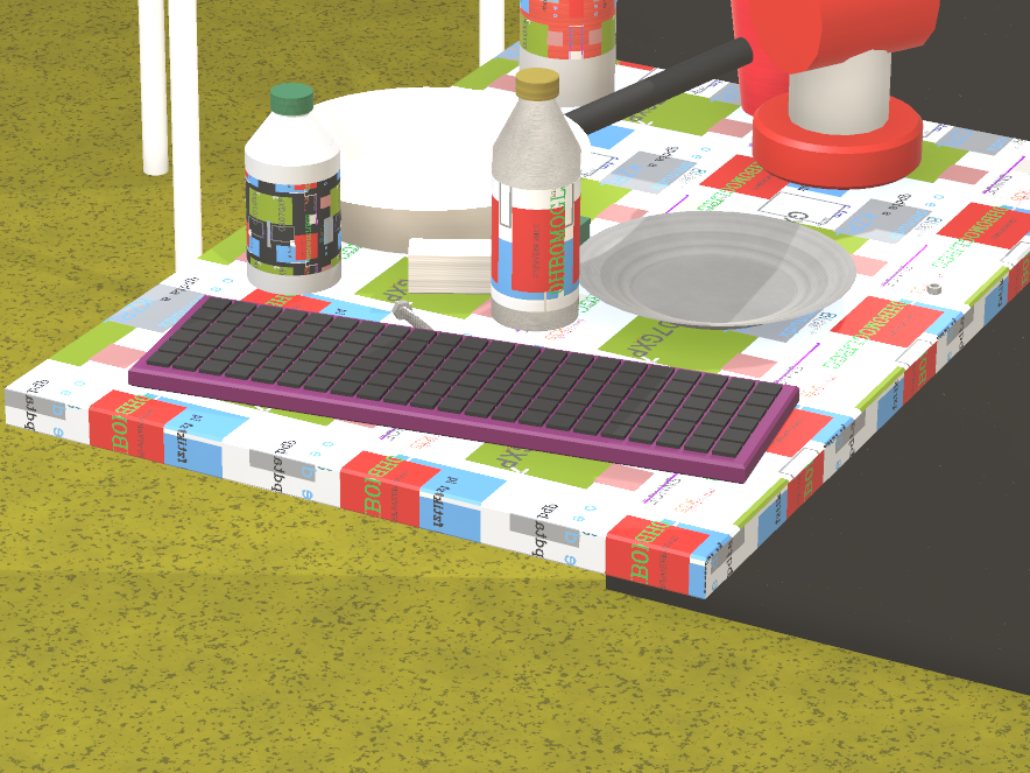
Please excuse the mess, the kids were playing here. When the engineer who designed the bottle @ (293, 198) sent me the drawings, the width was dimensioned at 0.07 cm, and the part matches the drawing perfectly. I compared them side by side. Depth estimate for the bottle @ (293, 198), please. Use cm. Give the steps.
0.07 cm can't be right, so I'll go by the picture.
Real size ≈ 6.6 cm
Endpoints: (246, 188), (340, 188)
Apparent size = 340 - 246 = 94 px
Focal length ≈ 4310 px
Distance = focal length * real size / apparent size = 4310 * 6.6 / 94 = 302.6 cm
